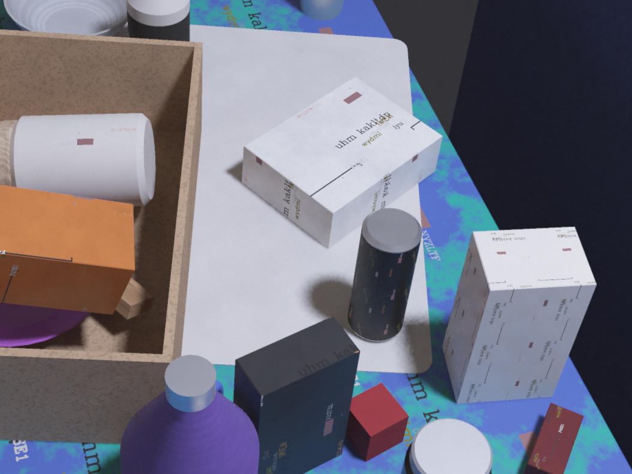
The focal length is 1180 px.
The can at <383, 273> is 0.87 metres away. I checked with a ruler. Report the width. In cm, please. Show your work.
Distance = 87.0 cm (as stated)
Edge pixels: (355, 270), (411, 279)
Apparent size = sqrt((411 - 355)**2 + (279 - 270)**2) = 57 px
True size = distance * apparent size / focal length = 87.0 * 57 / 1180 = 4.2 cm
